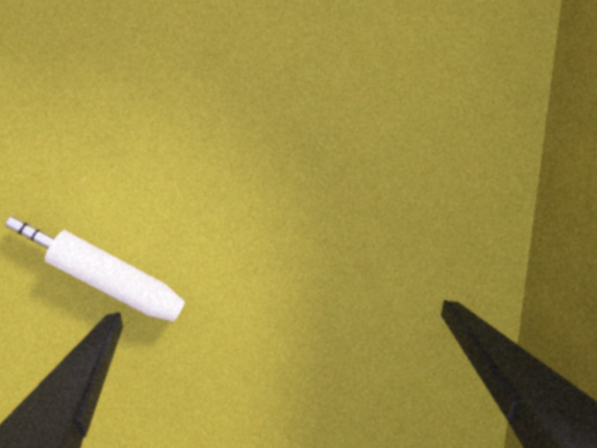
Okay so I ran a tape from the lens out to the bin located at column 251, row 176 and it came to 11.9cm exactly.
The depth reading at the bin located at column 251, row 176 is 11.9cm.
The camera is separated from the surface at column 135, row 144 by 11.3cm.
